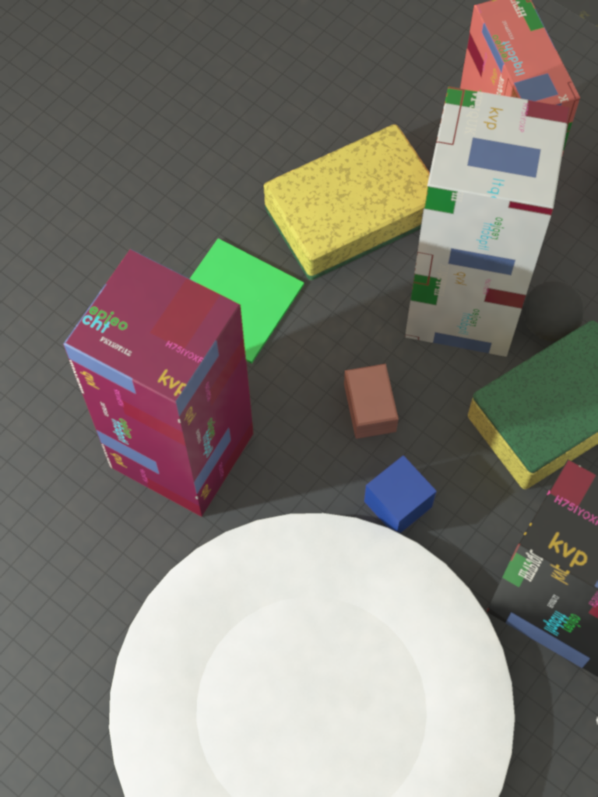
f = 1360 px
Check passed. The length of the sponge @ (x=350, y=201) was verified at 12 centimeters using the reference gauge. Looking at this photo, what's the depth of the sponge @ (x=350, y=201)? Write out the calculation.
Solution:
True size = 12.0 cm, as given
Edges: (281, 235), (425, 166)
Size in pixels = √((425 - 281)² + (235 - 166)²) = 160 px
Distance from the camera = focal length × true size / size in pixels = 1360 × 12.0 / 160 = 102.0 cm
